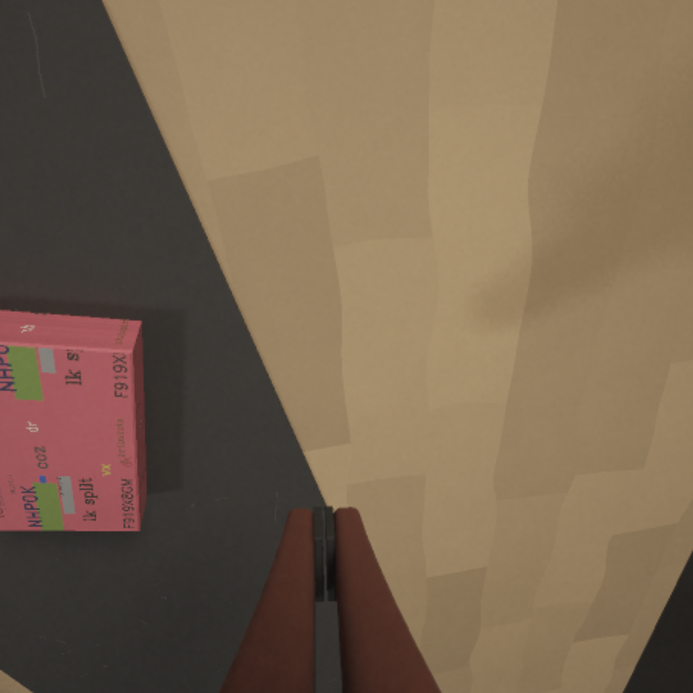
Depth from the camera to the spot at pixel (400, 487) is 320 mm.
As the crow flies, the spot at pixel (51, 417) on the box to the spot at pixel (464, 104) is 209 mm.
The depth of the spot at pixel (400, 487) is 320 mm.
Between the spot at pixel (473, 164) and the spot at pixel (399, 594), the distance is 299 mm.
